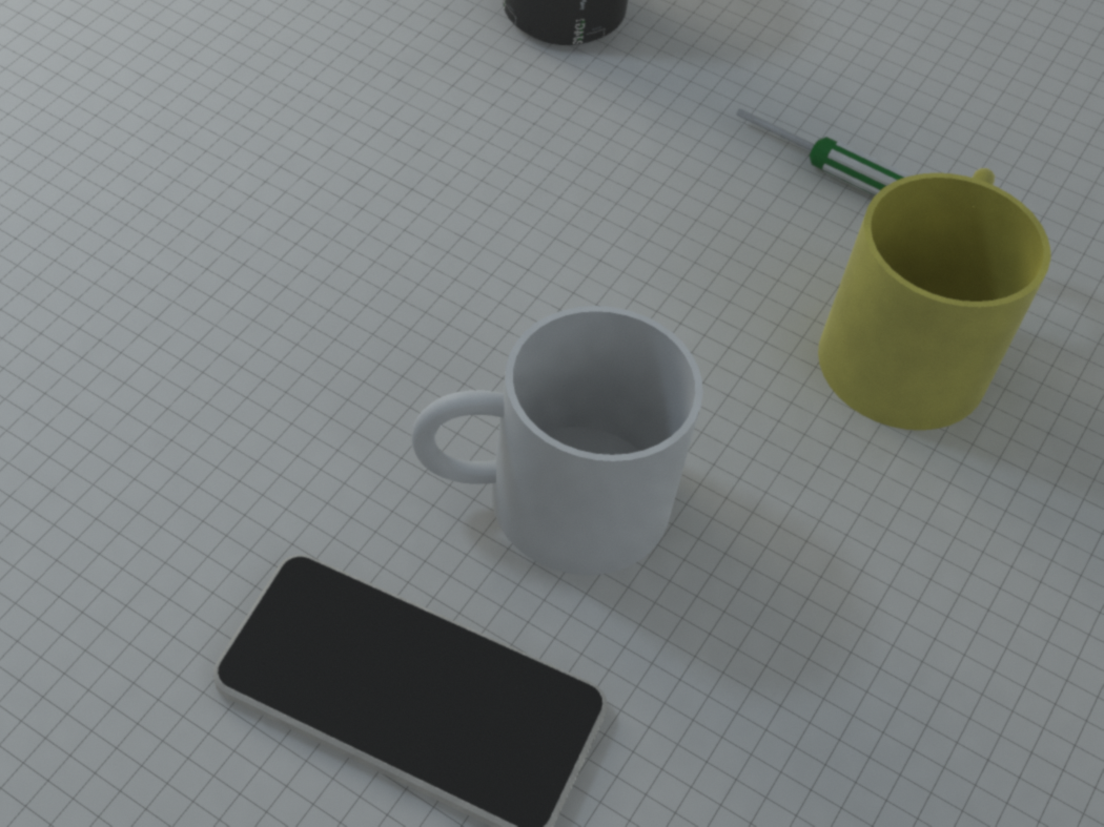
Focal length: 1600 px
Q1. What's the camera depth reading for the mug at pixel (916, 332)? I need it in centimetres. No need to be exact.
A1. 69

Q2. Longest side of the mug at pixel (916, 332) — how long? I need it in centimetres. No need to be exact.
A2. 12

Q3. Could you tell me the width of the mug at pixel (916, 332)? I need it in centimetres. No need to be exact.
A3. 8

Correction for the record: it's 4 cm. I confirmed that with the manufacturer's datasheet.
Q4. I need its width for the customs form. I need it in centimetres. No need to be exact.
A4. 4

